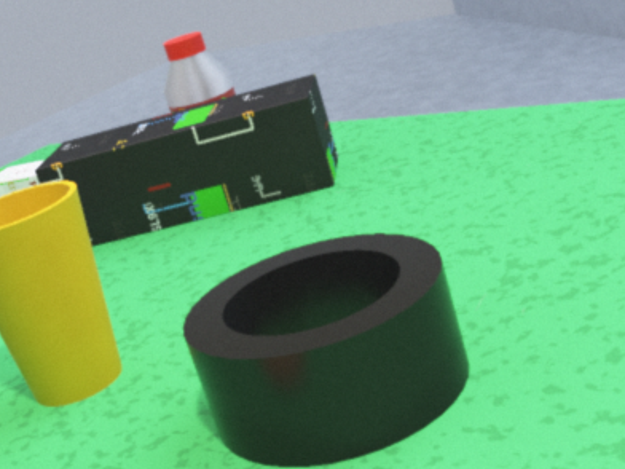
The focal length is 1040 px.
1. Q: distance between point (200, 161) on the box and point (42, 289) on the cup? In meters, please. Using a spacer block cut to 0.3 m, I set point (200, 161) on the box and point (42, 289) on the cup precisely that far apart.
0.3 m
